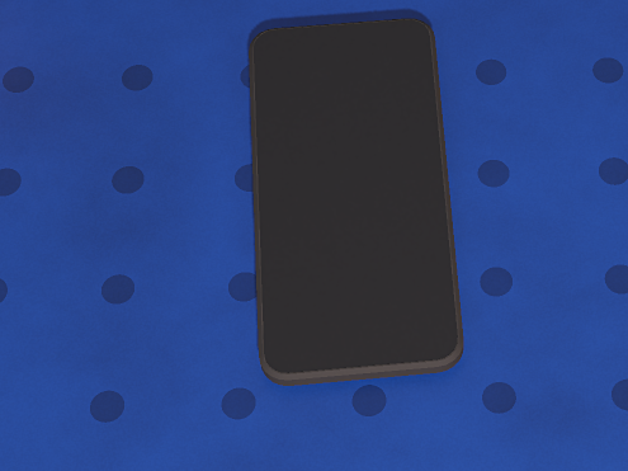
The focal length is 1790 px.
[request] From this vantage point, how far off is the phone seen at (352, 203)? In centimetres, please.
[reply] 64.4 cm
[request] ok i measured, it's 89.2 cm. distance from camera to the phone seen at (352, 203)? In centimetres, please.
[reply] 89.2 cm
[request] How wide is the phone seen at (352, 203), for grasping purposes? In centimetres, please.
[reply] 9.7 cm
